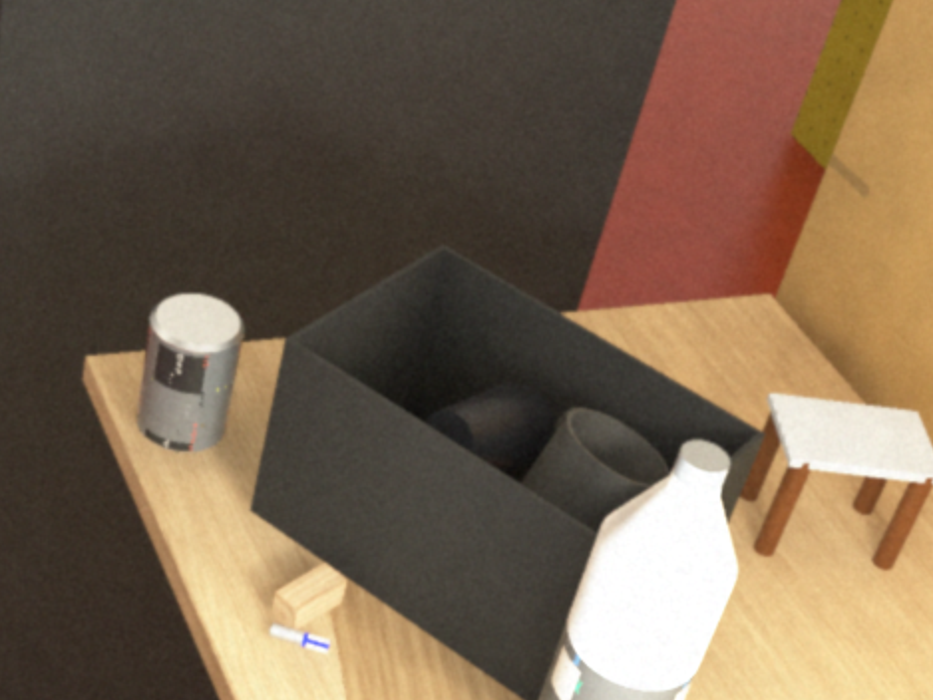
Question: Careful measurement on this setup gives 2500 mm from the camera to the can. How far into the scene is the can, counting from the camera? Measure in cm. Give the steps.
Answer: Distance from the camera ~ 250.0 cm, as given
So the depth is 250.0 cm.
